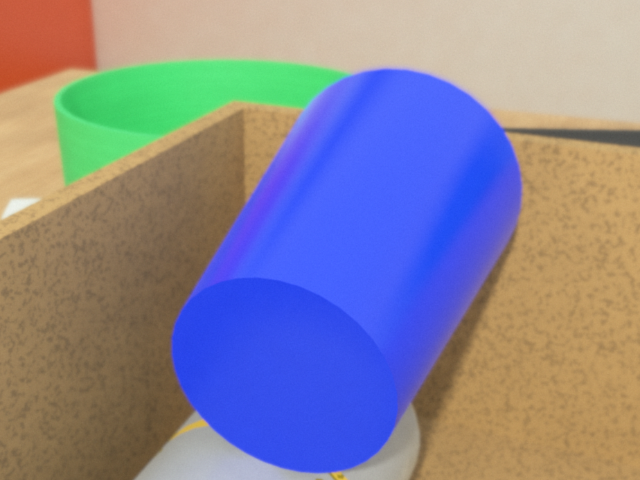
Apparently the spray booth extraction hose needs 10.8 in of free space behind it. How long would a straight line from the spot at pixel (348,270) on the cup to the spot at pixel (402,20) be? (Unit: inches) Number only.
143

